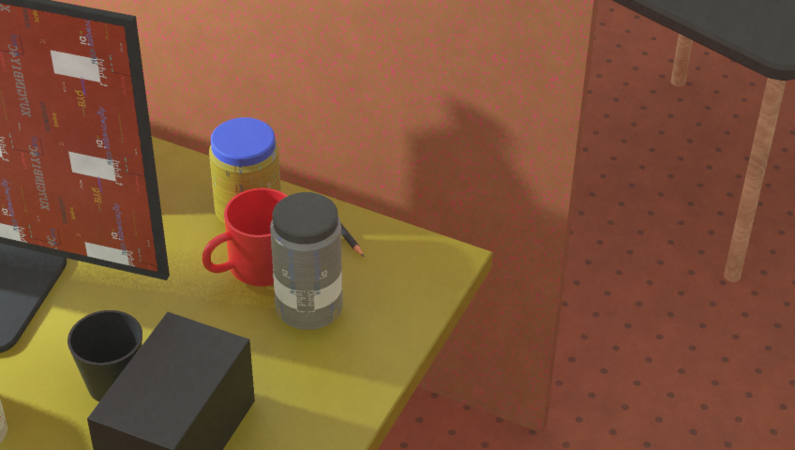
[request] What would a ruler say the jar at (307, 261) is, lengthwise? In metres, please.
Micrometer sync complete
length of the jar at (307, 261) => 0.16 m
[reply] It's 0.16 m long.
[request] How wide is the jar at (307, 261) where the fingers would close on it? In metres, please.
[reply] 0.08 m
